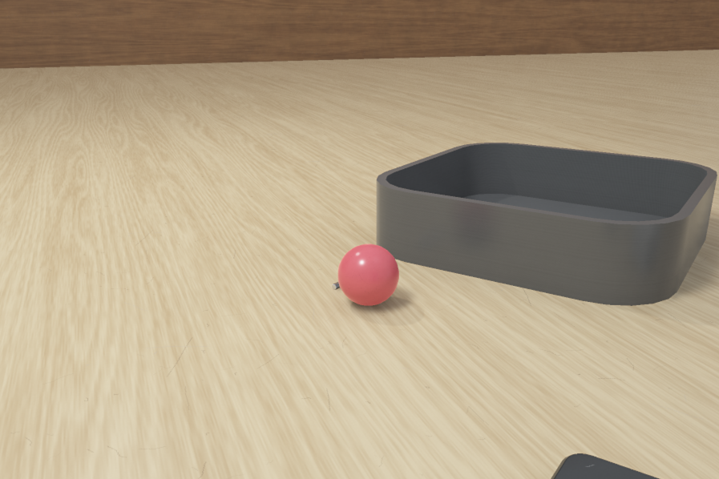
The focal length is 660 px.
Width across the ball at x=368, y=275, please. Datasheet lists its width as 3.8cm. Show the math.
Actual size ≈ 3.8 cm (given)
Answer: 3.8 cm
